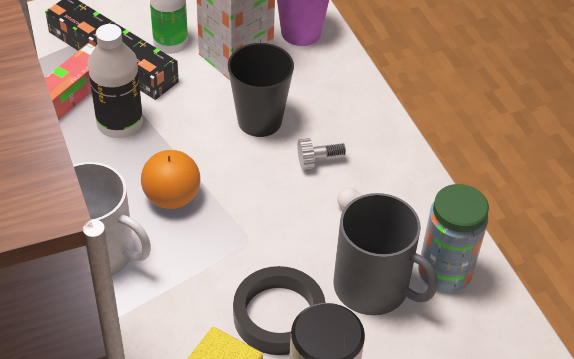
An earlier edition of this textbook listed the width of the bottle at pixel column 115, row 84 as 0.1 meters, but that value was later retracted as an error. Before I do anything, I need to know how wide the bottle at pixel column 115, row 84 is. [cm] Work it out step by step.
Depth ≈ 131.9 cm
Endpoints: (90, 84), (138, 77)
Size in the image = √((138 − 90)² + (84 − 77)²) = 49 px
Focal length ≈ 1070 px
Physical size = depth × size in the image ÷ focal length = 131.9 × 49 ÷ 1070 = 6.0 cm
